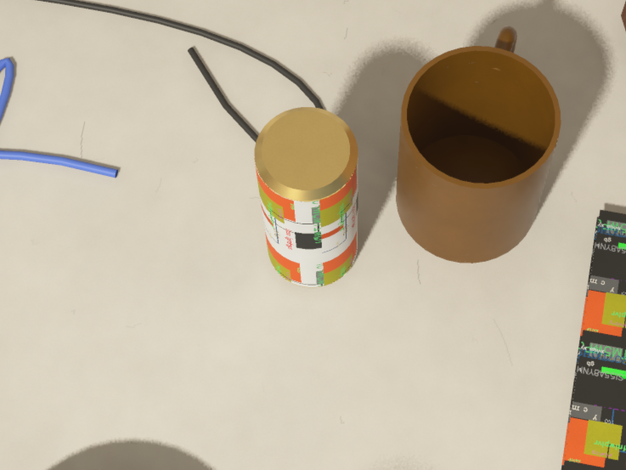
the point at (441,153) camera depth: 0.878 metres.
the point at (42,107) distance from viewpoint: 0.902 metres.
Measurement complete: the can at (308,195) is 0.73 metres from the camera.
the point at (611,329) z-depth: 0.825 metres.
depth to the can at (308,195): 0.73 metres.
